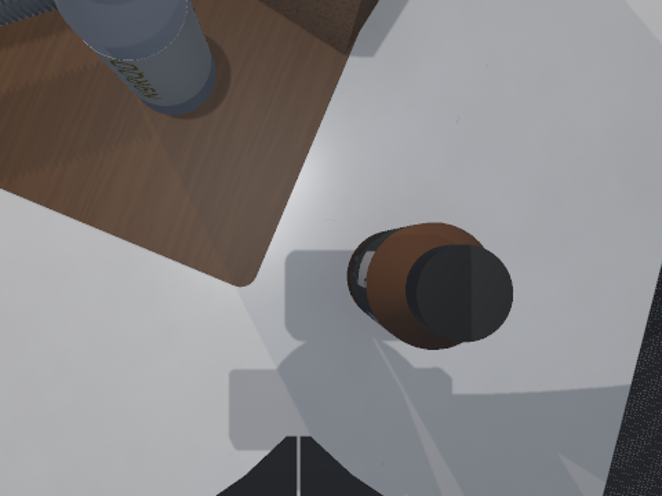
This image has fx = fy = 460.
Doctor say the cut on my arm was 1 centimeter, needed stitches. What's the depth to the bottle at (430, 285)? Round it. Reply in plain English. 14 centimeters from the camera.
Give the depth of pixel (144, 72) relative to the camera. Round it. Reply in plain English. 17 centimeters or so.
